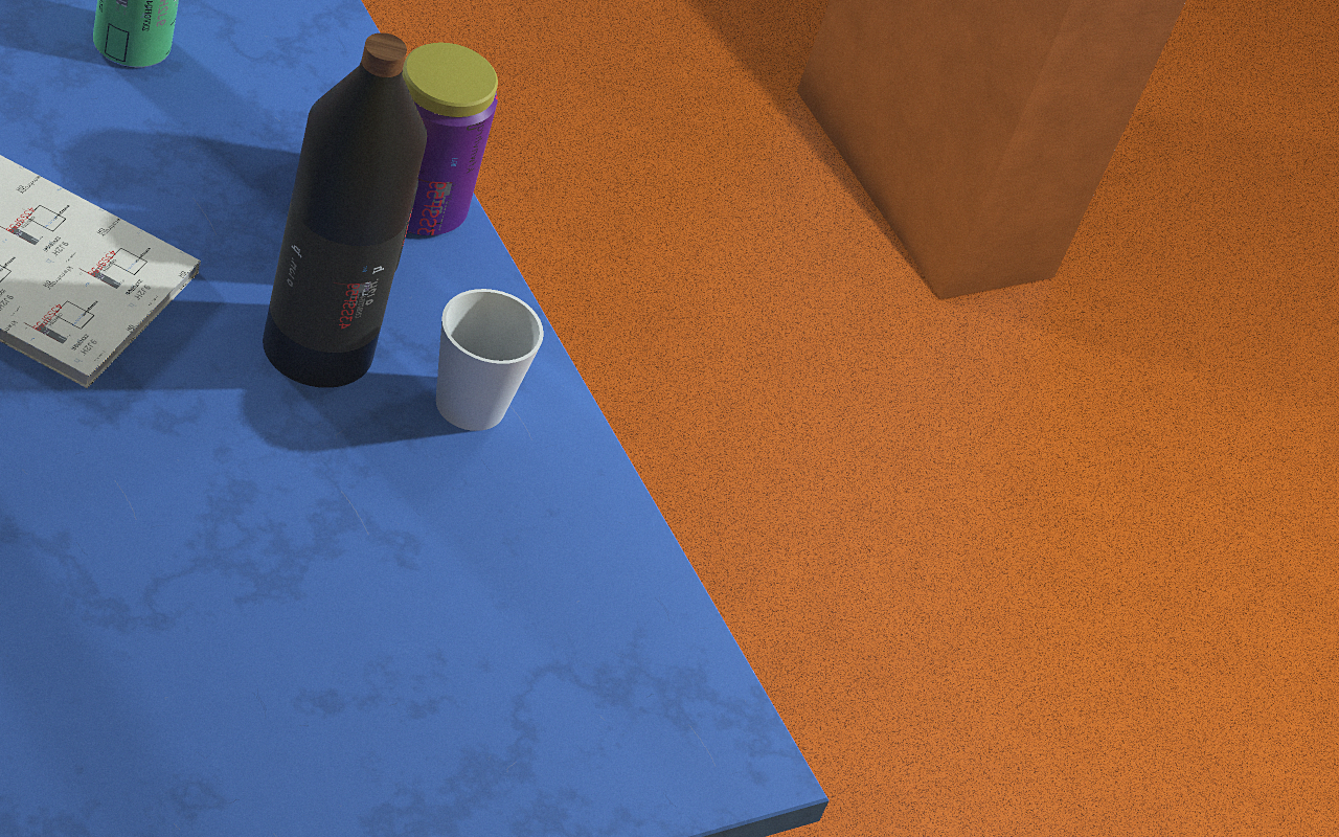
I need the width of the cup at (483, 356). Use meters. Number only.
0.07

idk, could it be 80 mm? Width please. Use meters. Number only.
0.07

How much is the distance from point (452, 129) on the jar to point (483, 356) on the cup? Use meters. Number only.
0.18

